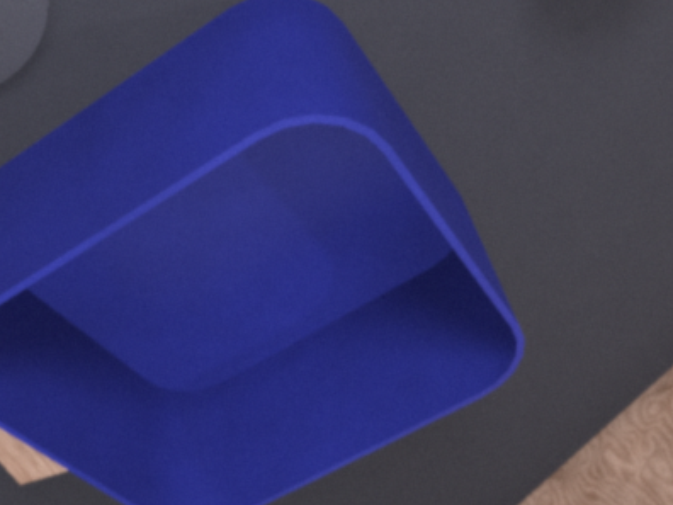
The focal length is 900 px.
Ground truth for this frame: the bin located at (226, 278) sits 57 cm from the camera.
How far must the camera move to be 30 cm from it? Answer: 27 cm
